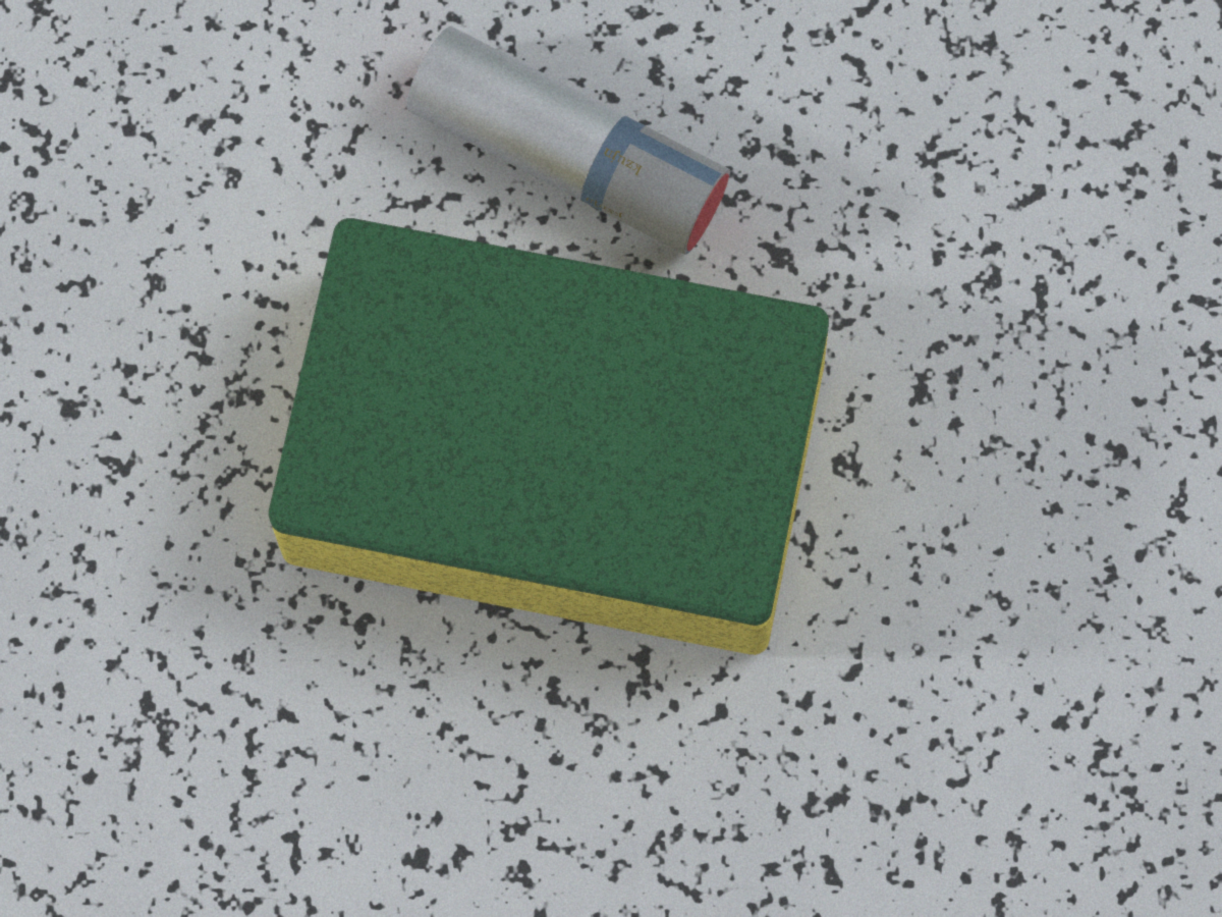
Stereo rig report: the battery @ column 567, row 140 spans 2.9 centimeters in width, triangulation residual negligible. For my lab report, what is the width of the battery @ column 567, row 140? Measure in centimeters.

2.9 centimeters.

